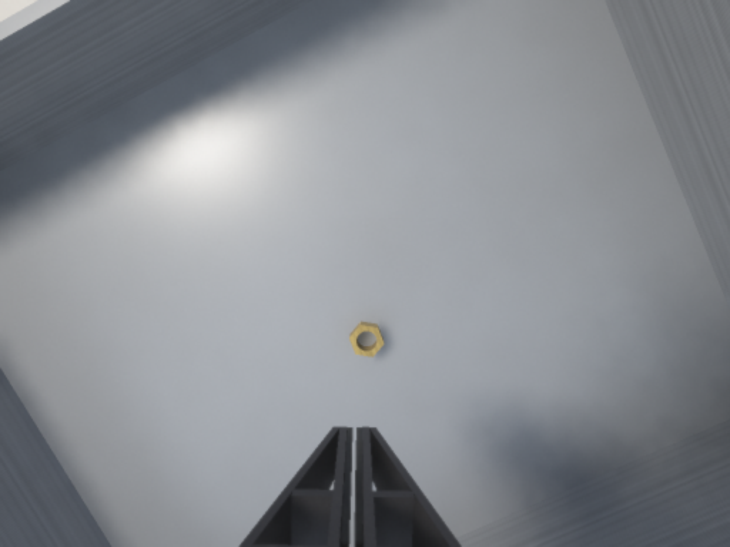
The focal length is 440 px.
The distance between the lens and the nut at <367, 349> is 18.7 centimeters.
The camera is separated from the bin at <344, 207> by 18.4 centimeters.
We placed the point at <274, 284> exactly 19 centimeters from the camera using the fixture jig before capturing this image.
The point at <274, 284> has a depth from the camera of 19 centimeters.
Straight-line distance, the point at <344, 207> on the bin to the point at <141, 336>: 10.6 centimeters.
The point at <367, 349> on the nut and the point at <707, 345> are 14.7 centimeters apart.
